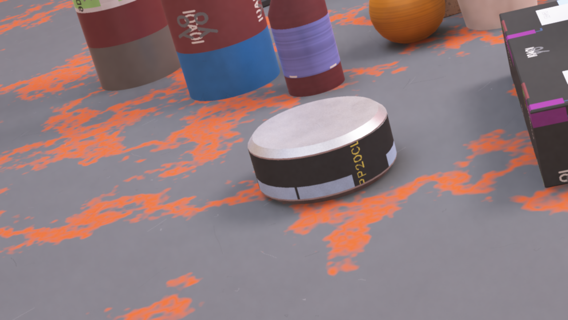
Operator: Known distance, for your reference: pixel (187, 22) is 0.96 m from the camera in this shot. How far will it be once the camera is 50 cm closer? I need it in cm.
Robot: 46
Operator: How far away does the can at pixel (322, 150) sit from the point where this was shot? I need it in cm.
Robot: 69.9
